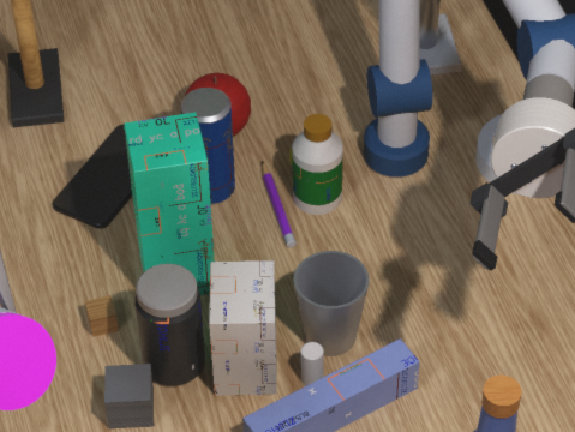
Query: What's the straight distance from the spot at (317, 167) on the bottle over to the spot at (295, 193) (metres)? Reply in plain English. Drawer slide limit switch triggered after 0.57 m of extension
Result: The 3D distance between the spot at (317, 167) on the bottle and the spot at (295, 193) comes to 0.06 m.
